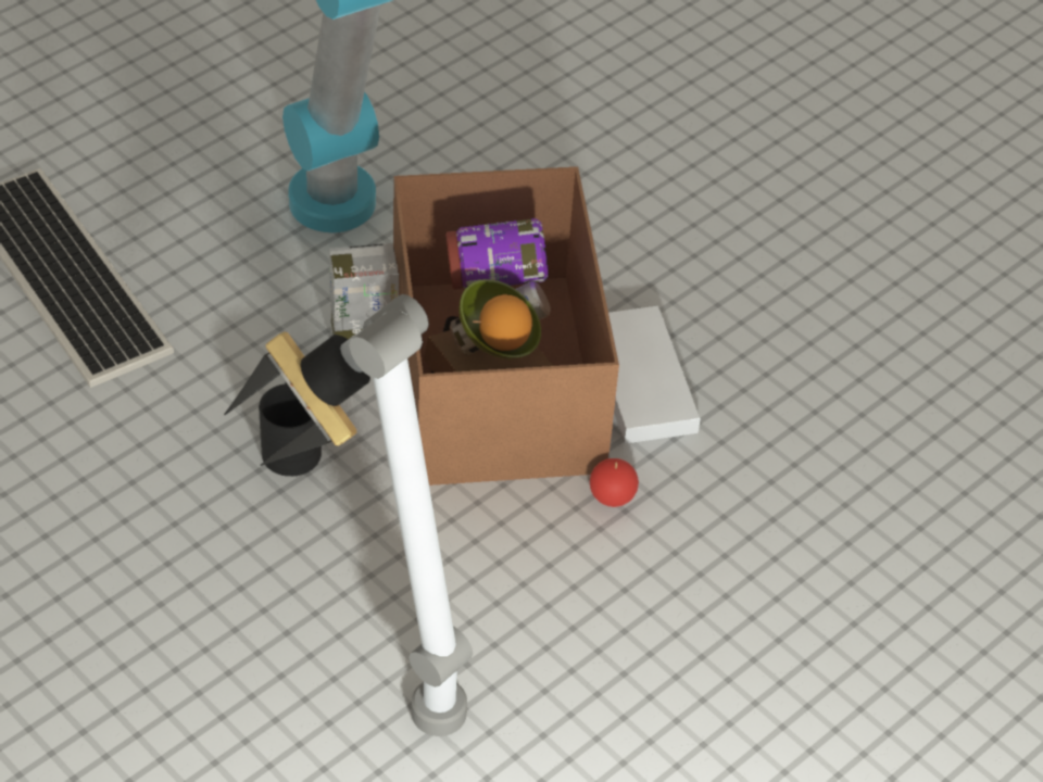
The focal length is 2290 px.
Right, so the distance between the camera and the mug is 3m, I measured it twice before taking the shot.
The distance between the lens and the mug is 3m.
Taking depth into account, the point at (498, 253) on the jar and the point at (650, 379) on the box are 0.3m apart.
